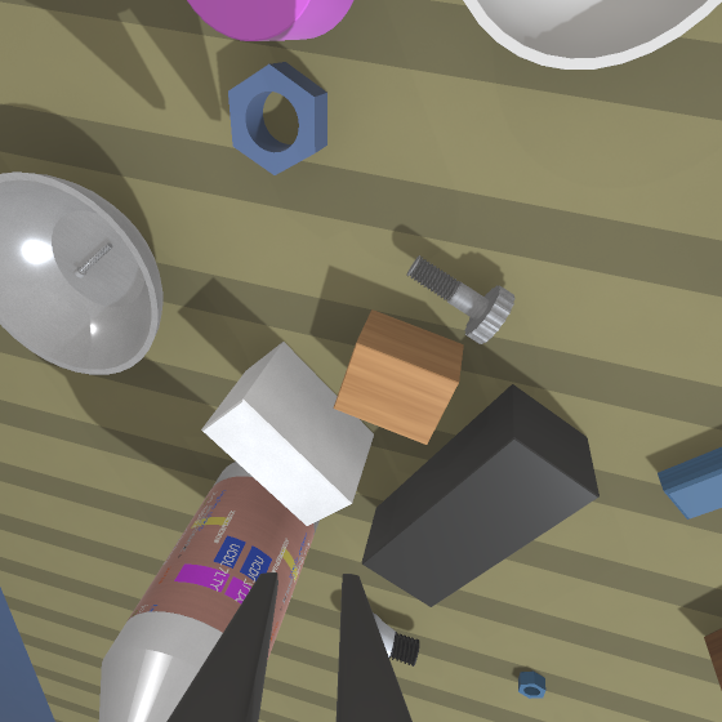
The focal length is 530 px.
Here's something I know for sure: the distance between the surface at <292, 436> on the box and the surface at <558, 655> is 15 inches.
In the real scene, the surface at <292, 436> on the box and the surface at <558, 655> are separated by 15 inches, point to point.
